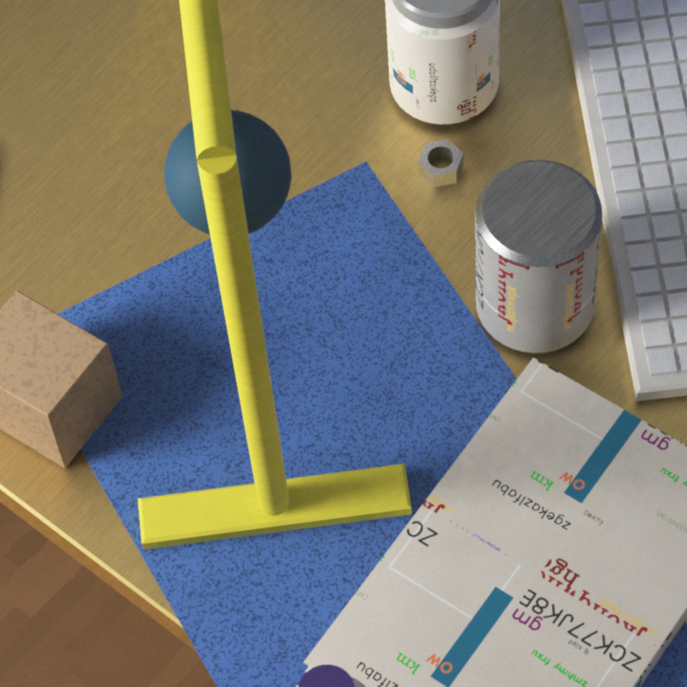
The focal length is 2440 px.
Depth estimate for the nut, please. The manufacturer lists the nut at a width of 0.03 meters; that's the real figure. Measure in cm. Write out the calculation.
Actual size ≈ 3.0 cm (given)
Edge pixels: (418, 163), (463, 163)
Size in the image = 463 − 418 = 45 px
Depth = focal length × actual size ÷ size in the image = 2440 × 3.0 ÷ 45 = 162.7 cm
